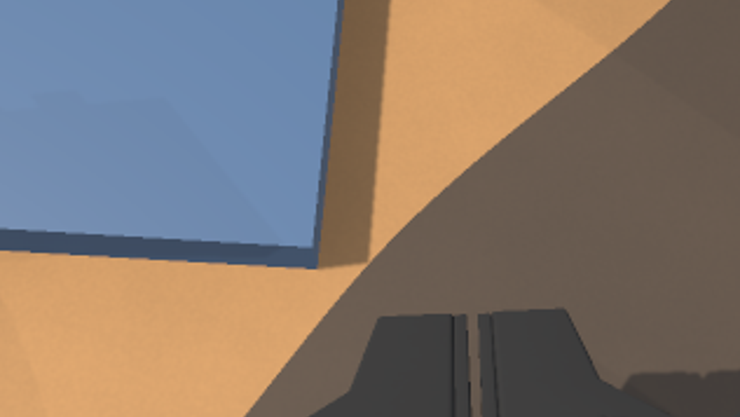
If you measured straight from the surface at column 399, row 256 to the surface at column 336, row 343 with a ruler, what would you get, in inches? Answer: About 0.6 inches.
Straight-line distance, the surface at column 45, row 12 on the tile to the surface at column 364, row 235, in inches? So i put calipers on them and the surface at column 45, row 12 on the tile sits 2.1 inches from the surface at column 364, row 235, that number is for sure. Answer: 2.1 inches.
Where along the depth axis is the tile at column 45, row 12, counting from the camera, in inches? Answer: About 6.1 inches.
